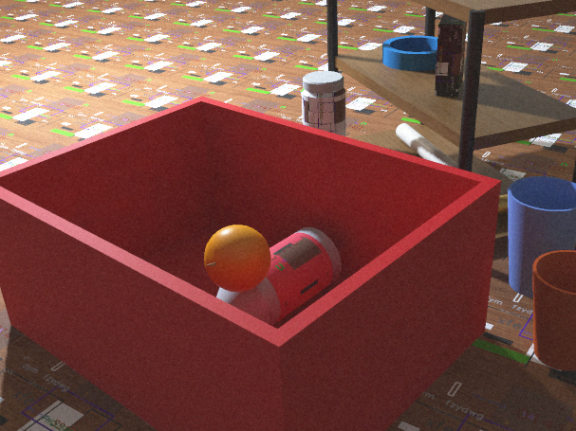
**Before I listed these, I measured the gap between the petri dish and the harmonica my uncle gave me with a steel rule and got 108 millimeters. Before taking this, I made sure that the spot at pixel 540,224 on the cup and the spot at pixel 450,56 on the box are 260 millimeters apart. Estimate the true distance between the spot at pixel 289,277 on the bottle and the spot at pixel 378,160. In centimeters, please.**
Roughly 14.7 centimeters.

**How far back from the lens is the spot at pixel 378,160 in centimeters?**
Roughly 72.4 centimeters.

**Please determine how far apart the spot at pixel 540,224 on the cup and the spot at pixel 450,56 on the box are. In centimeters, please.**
26 centimeters.

